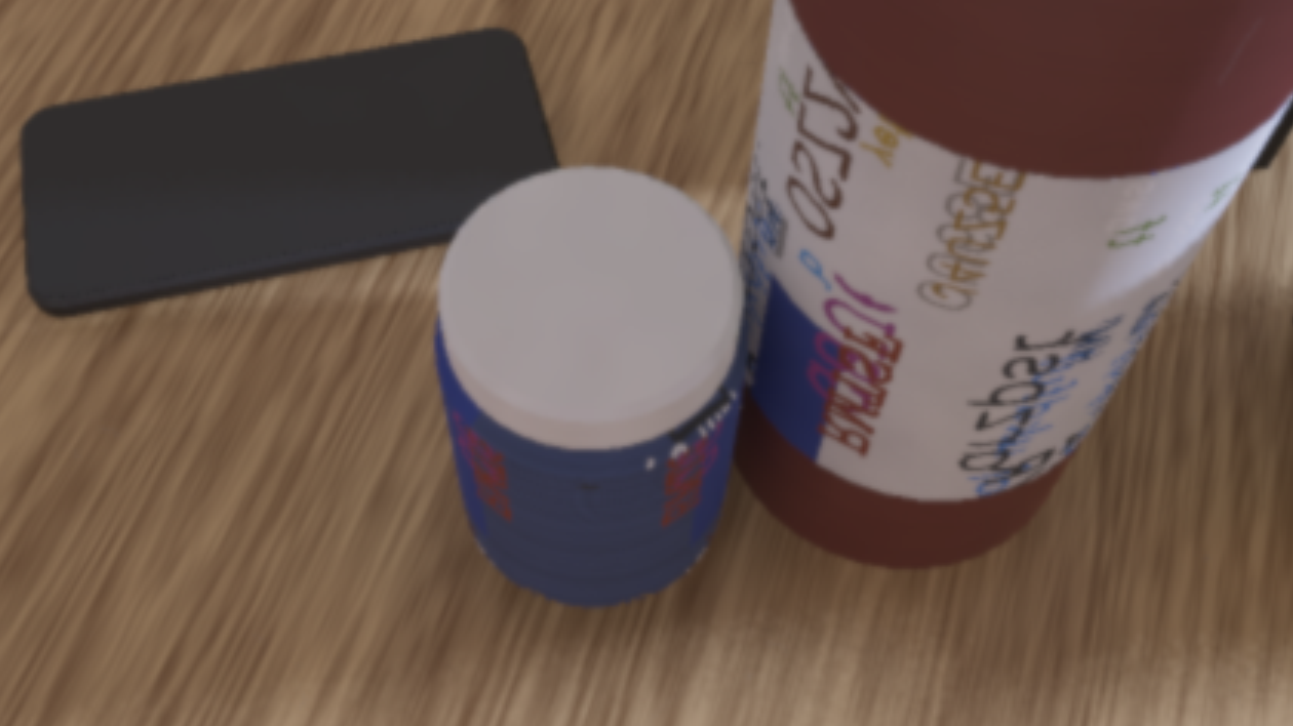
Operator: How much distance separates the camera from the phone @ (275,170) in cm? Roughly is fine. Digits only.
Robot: 41
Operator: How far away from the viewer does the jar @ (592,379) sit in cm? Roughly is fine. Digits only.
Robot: 27
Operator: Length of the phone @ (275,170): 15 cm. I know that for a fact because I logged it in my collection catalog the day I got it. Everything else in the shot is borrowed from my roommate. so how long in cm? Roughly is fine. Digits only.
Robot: 15
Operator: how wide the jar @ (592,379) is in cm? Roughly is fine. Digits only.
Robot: 6
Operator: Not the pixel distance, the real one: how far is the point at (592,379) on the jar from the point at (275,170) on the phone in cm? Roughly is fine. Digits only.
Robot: 18
